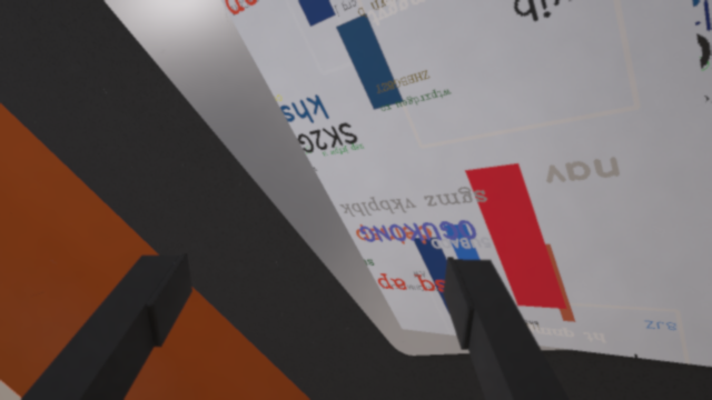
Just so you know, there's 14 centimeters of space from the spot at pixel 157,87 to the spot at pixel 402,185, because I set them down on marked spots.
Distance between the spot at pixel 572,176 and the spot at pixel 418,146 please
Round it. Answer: ~5 centimeters
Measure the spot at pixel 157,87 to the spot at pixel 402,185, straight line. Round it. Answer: 14 centimeters
